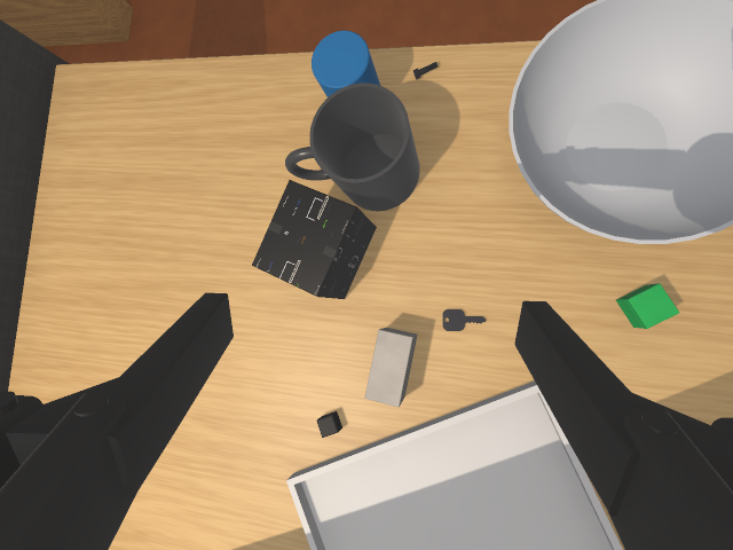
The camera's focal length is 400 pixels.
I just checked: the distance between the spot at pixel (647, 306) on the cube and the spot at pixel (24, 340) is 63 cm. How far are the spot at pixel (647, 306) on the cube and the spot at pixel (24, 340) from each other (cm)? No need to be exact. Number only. 63
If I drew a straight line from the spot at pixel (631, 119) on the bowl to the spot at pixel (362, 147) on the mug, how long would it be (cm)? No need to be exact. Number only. 23
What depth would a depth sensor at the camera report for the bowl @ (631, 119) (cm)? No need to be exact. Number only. 34
